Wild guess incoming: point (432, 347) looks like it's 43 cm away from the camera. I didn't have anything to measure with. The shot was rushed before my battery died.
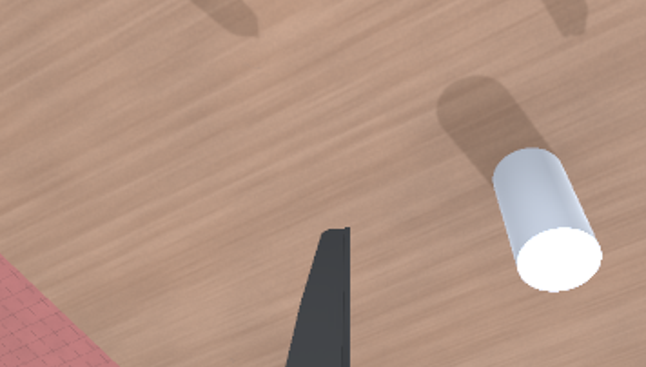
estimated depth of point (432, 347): 20 cm
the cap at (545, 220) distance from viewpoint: 13 cm
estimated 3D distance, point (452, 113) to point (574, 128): 3 cm
